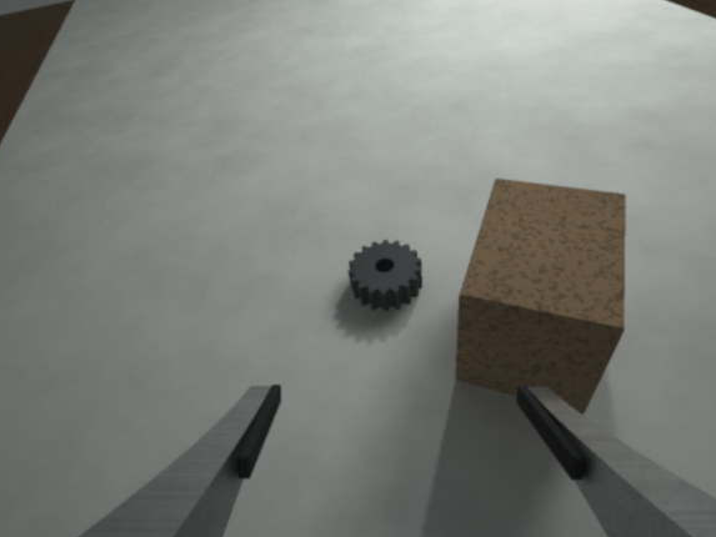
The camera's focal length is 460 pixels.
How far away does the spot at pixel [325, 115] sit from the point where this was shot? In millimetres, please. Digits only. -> 475
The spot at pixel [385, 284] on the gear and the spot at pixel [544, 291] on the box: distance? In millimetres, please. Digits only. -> 108
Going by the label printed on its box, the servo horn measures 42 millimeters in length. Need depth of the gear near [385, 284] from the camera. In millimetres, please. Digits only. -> 283
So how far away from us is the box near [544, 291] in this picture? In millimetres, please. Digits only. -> 195
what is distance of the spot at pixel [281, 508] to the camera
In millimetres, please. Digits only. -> 220
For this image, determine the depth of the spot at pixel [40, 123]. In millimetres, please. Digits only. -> 547
